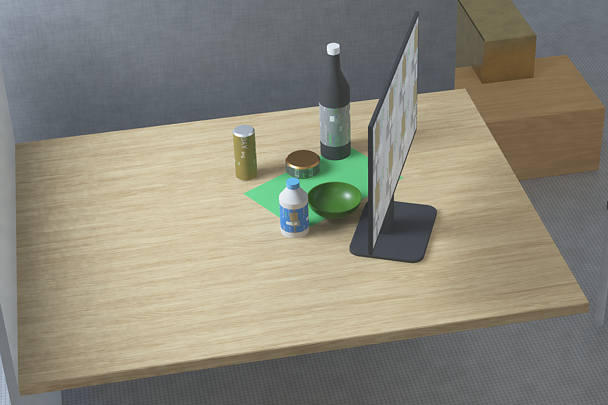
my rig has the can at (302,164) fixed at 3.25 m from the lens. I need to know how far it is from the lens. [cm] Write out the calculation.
Distance from the camera = 325.0 cm (from the question)
There's nothing to calculate: the depth is 325.0 cm.
